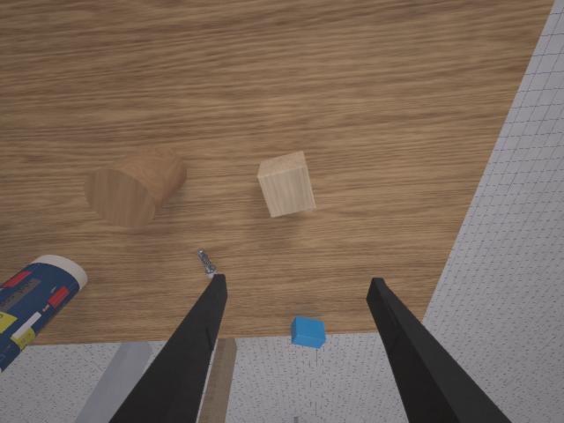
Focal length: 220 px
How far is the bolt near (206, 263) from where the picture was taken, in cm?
29 centimeters
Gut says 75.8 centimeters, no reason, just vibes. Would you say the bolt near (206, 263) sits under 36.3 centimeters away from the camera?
Yes
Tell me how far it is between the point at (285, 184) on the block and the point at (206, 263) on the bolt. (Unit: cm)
16.5 centimeters
